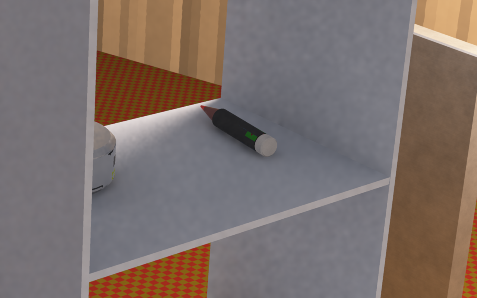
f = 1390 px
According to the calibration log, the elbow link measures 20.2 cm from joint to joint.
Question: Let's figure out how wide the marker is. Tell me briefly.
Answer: Around 1.6 cm across.

